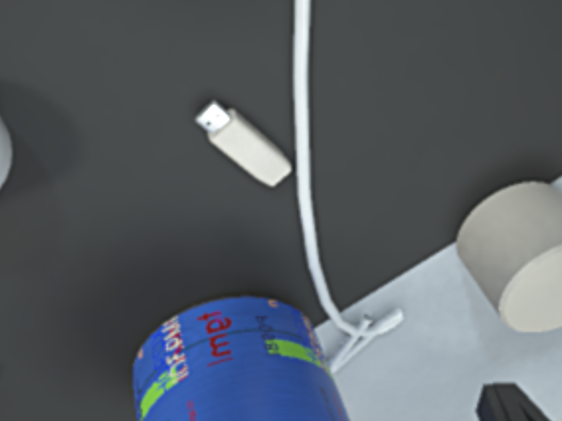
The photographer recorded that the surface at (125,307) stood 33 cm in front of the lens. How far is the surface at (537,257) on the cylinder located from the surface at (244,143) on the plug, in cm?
about 14 cm

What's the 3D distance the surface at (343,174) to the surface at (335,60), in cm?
about 6 cm

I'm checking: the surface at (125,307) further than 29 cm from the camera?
yes

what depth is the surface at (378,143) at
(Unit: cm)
about 31 cm

